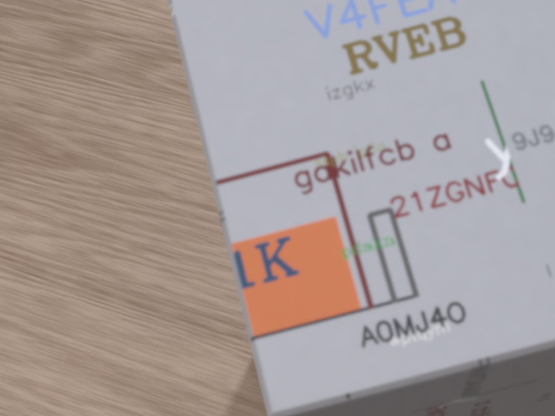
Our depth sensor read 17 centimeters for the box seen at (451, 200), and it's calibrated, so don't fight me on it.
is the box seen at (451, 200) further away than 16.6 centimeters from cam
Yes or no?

Yes

